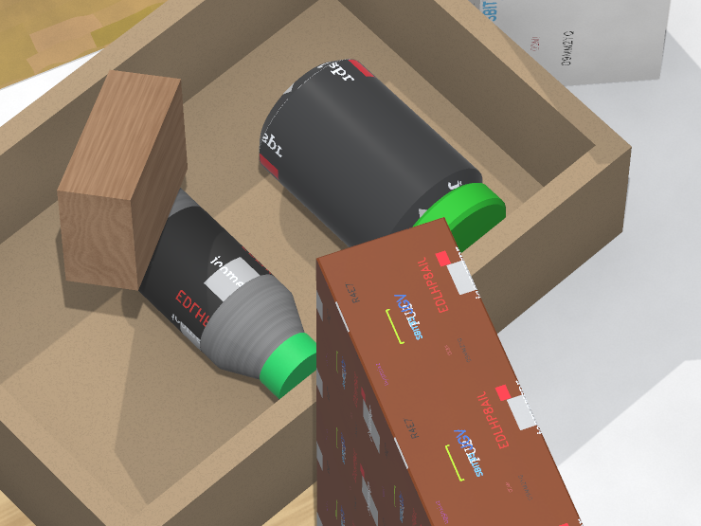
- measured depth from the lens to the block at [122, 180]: 203 centimeters
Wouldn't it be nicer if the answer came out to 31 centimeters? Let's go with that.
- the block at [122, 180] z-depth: 203 centimeters
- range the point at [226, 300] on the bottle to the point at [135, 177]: 8 centimeters
